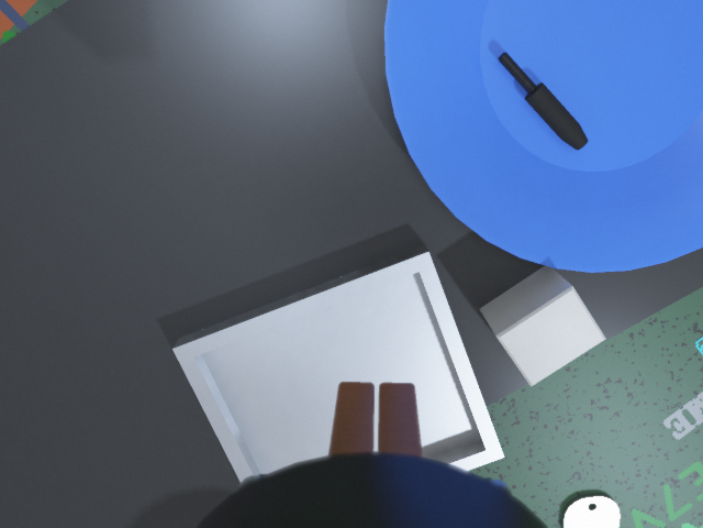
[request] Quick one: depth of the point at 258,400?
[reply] That's 27.2 cm.
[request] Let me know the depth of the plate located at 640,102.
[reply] 24 cm or so.
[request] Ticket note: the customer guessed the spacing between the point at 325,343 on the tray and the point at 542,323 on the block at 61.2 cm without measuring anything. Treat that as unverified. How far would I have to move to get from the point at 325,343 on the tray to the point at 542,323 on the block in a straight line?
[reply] I'd say 8.8 cm.
